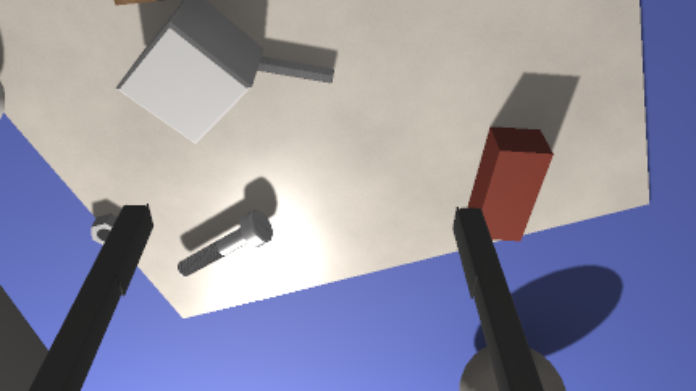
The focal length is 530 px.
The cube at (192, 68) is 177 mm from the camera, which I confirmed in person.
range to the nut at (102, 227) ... 261 mm
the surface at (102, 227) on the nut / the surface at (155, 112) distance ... 101 mm
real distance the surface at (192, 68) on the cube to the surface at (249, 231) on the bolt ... 97 mm
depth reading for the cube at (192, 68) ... 177 mm
